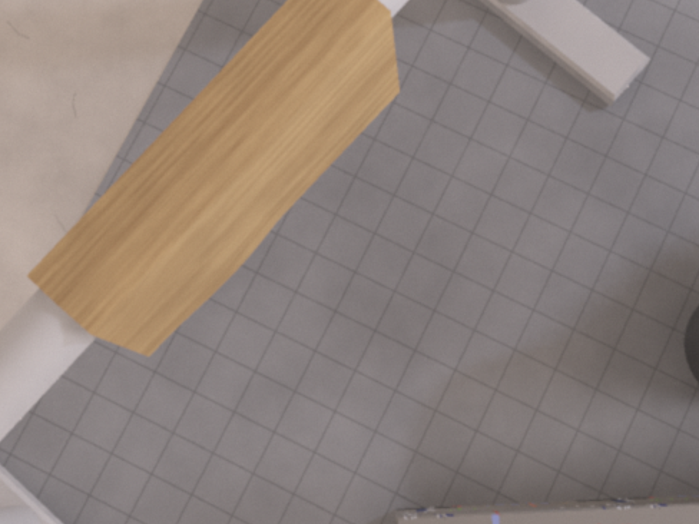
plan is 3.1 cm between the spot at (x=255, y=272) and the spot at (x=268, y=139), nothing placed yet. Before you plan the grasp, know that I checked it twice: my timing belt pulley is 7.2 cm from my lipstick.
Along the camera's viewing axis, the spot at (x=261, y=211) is 36.7 cm out.
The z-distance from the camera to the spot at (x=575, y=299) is 49.9 cm.
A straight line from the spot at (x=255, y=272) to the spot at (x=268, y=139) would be 19 cm long.
